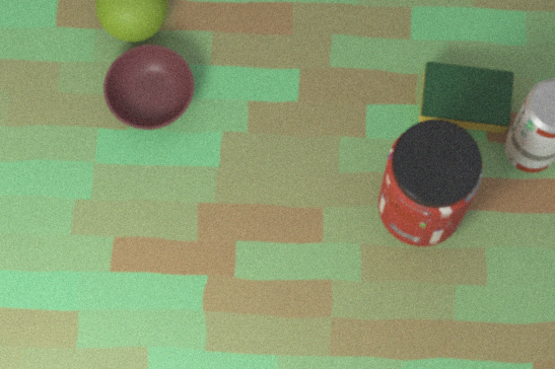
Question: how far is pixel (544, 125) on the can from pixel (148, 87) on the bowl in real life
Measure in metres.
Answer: 0.404 metres.

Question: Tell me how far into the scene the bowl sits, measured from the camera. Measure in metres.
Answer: 1.253 metres.

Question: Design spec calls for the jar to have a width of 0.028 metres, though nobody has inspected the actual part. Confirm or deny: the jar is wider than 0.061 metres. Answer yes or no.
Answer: Yes.

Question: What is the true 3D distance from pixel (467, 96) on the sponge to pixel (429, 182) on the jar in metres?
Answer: 0.186 metres.

